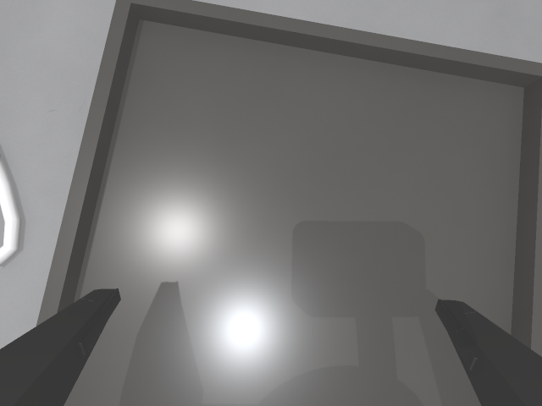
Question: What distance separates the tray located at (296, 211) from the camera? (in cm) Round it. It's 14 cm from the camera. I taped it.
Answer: 14 cm.

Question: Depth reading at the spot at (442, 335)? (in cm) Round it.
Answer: 14 cm.

